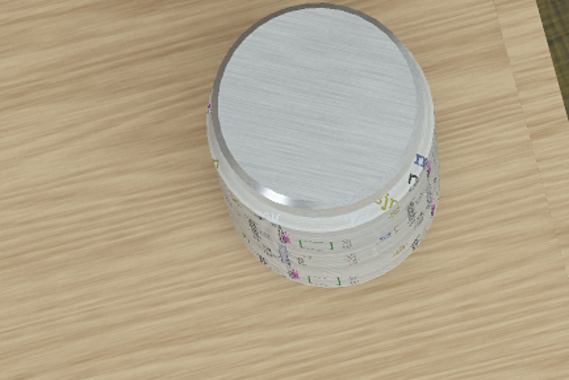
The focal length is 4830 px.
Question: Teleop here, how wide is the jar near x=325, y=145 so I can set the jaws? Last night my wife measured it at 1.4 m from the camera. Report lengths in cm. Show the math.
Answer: Depth = 140.0 cm (given)
Edges: (216, 166), (433, 123)
Size in the image = sqrt((433 - 216)**2 + (166 - 123)**2) = 221 px
Physical size = depth * size in the image / focal length = 140.0 * 221 / 4830 = 6.4 cm
